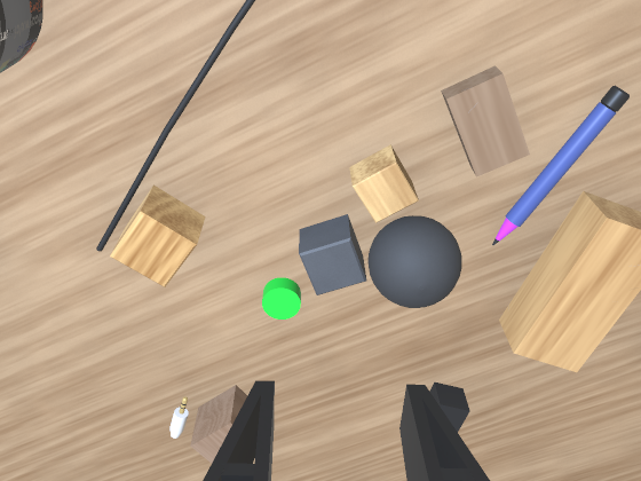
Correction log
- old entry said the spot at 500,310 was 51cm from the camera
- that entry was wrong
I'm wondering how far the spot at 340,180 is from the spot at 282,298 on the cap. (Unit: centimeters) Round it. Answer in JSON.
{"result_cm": 8}
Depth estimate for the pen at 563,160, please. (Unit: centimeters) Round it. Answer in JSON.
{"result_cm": 33}
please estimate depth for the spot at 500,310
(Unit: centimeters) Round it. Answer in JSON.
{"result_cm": 39}
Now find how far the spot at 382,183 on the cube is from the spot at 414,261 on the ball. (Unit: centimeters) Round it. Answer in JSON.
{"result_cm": 4}
